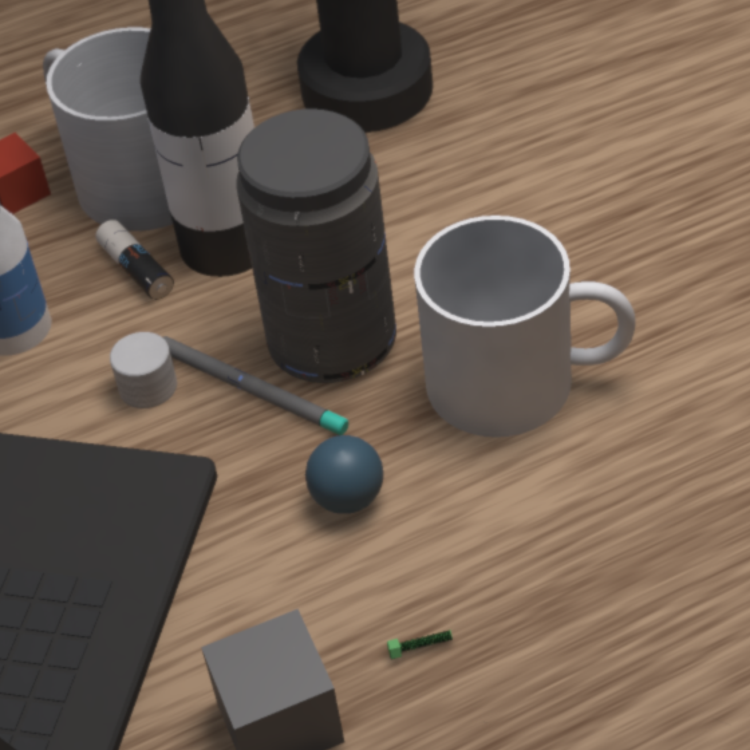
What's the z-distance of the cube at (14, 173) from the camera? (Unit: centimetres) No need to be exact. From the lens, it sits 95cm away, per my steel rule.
95cm

